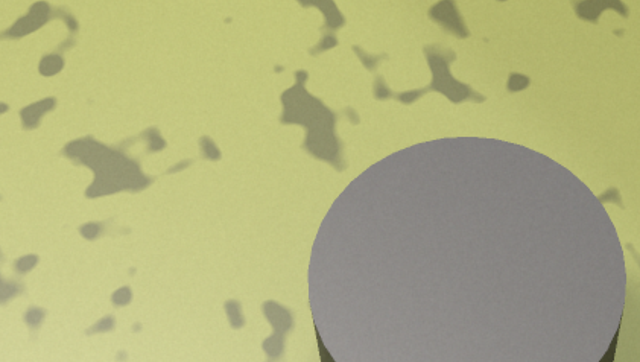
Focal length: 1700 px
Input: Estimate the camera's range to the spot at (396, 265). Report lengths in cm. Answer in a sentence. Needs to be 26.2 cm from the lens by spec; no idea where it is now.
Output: It's 20.7 cm away.
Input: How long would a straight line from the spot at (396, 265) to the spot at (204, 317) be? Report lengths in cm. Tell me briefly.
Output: Around 3.5 cm, point to point.
